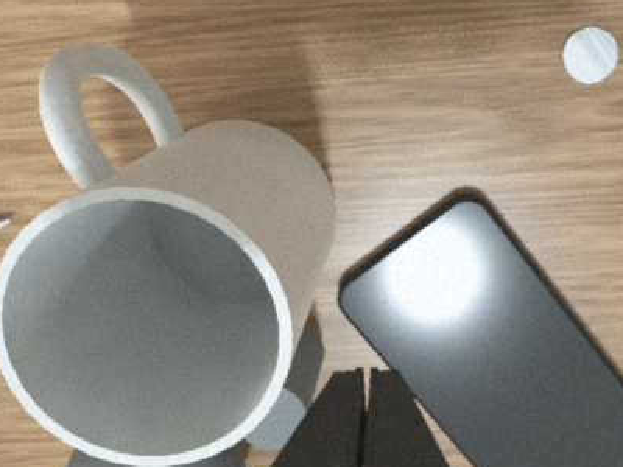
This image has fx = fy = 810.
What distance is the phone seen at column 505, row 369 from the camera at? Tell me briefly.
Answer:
Roughly 30.9 centimetres from the viewpoint.
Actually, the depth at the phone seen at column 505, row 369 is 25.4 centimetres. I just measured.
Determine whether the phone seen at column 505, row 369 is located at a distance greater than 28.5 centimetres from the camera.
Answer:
no
